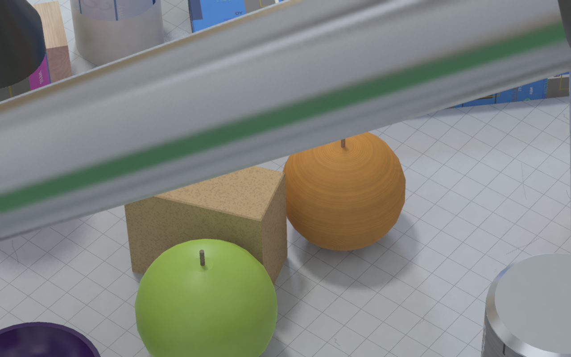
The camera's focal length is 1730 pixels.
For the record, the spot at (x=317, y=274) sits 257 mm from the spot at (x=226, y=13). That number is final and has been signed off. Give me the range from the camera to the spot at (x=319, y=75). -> 608 mm.
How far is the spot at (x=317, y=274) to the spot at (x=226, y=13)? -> 257 mm.
